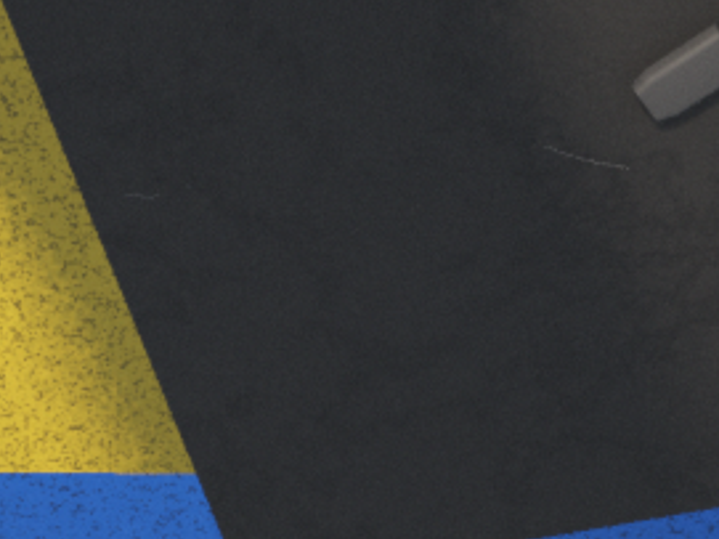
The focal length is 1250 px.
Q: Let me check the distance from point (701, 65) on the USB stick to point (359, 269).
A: roughly 129 mm
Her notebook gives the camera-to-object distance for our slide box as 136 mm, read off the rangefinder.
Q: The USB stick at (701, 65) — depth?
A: roughly 399 mm
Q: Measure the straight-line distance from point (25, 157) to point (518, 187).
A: roughly 164 mm
